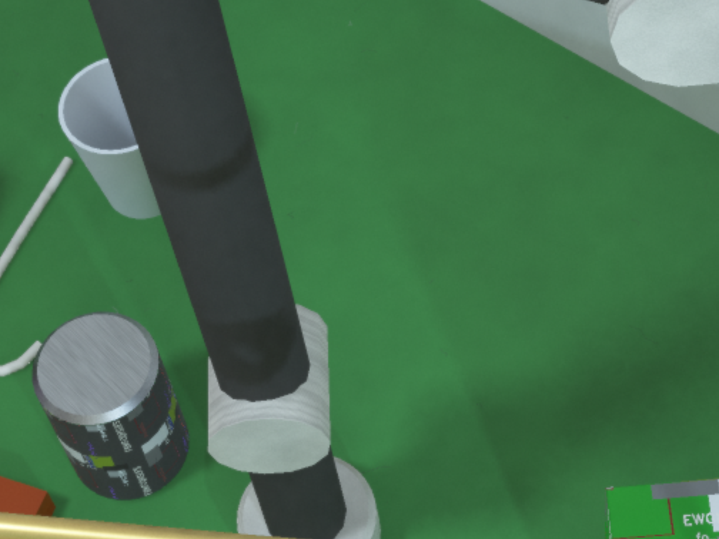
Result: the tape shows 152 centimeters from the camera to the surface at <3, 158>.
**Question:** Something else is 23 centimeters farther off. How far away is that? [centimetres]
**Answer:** 175 centimeters

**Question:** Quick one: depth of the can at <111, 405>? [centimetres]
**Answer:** approx. 125.9 centimeters

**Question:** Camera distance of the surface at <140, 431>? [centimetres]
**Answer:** approx. 128.5 centimeters

